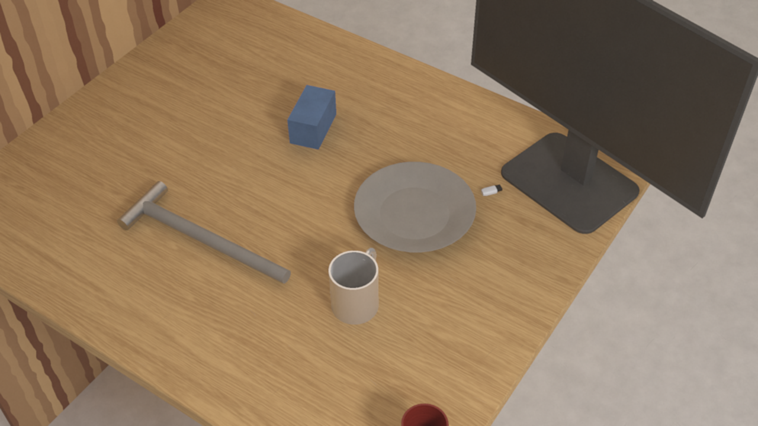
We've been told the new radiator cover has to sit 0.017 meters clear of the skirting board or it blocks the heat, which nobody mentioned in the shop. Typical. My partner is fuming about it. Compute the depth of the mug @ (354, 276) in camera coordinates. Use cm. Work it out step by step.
True span ≈ 7.8 cm
Opposite edges: (329, 288), (378, 285)
Span in the image = sqrt((378 - 329)^2 + (288 - 285)^2) = 49 px
Focal length ≈ 960 px
Distance = focal length * true span / span in the image = 960 * 7.8 / 49 = 152.8 cm
